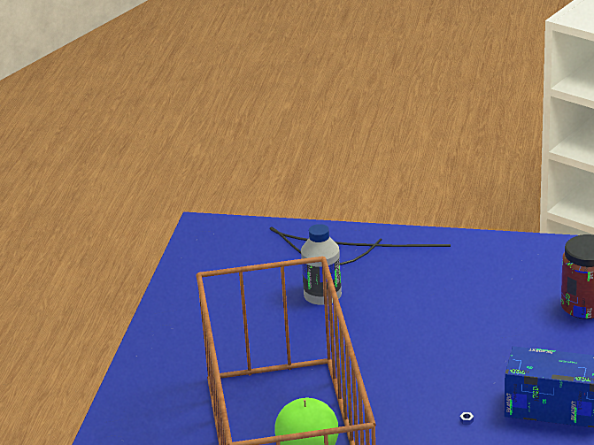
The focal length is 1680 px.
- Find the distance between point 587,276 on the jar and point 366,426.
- 2 feet.
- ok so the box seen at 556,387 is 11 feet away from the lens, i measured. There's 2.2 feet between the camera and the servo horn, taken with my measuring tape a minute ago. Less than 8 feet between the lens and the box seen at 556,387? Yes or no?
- No.
